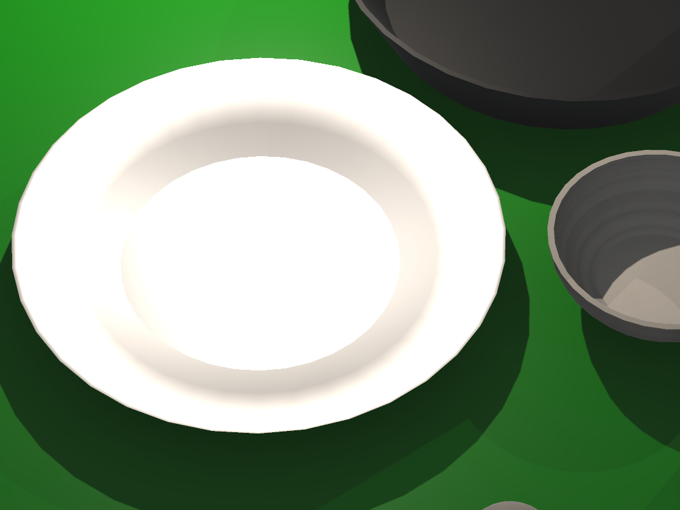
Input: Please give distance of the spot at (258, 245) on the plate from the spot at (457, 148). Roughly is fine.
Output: 11 cm
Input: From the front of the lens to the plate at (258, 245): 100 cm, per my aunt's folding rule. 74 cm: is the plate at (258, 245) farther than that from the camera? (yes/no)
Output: yes
